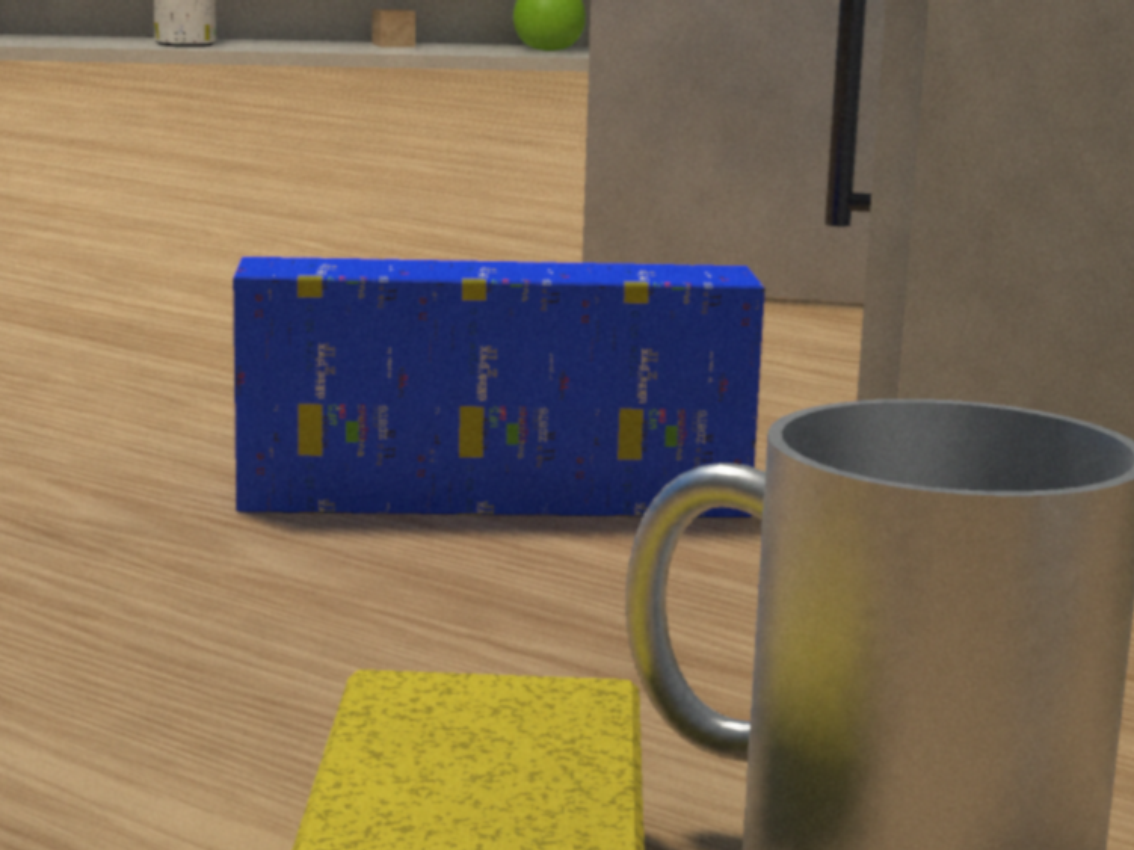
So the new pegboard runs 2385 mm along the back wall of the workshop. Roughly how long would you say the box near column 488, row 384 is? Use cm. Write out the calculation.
Depth ≈ 75.8 cm
Endpoints: (235, 384), (759, 390)
Size in pixels = √((759 - 235)² + (390 - 384)²) = 524 px
Focal length ≈ 2200 px
True size = depth · size in pixels / focal length = 75.8 · 524 / 2200 = 18.1 cm
